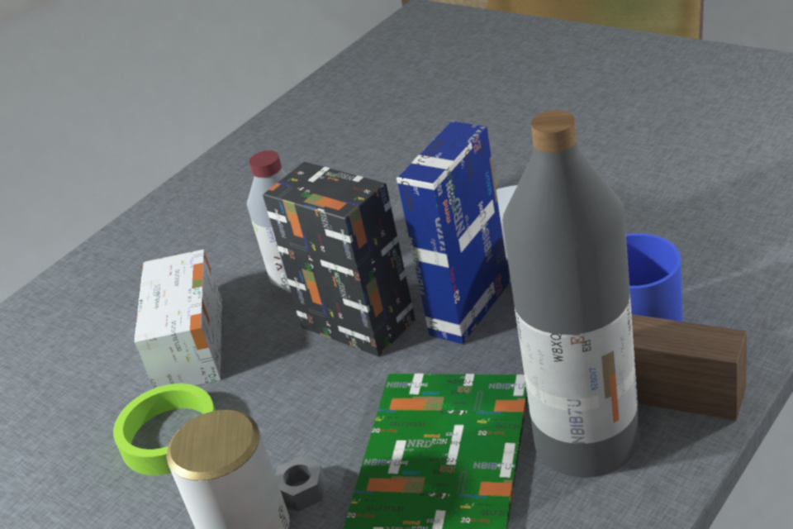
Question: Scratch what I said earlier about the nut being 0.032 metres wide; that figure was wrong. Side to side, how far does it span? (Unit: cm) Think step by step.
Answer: Depth ≈ 95.2 cm
Edges: (280, 490), (323, 475)
Apparent size = sqrt((323 - 280)^2 + (490 - 475)^2) = 46 px
Focal length ≈ 1140 px
True size = depth * apparent size / focal length = 95.2 * 46 / 1140 = 3.8 cm
